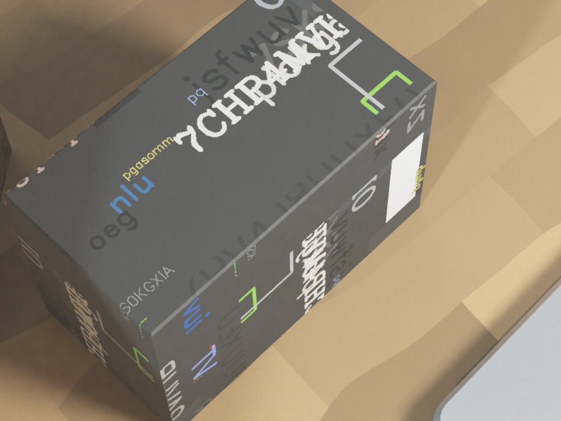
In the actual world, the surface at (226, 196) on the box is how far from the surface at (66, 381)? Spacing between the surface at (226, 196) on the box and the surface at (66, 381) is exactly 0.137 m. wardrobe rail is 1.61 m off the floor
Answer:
0.137 m.
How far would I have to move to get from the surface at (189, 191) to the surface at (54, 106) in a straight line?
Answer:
Approx. 0.176 m.
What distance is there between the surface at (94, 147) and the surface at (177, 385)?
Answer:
Approx. 0.104 m.
